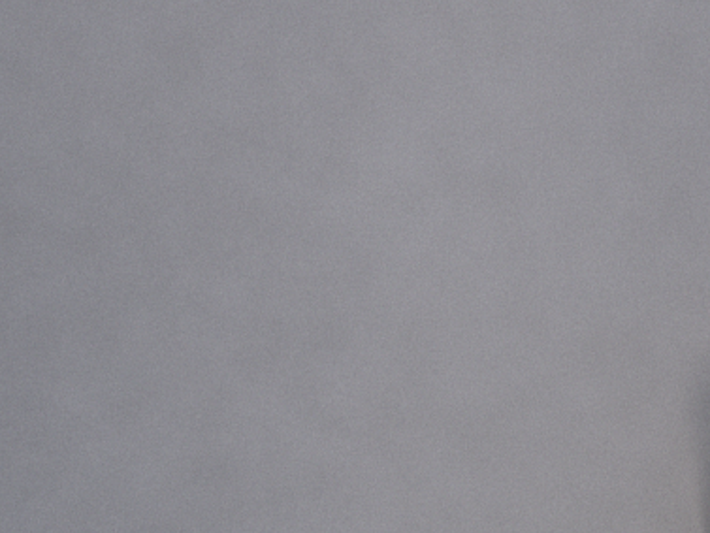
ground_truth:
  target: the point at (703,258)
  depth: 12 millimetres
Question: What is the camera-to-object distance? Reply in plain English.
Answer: 12 millimetres can't be right. It looks like about 221 millimetres.

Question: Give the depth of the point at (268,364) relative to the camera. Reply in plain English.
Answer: I'd say 235 millimetres.

